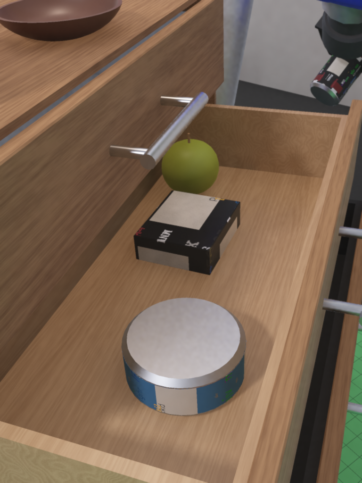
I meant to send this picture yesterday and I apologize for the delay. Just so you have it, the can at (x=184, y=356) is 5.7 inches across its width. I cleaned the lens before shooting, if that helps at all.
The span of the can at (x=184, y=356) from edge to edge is 5.7 inches.
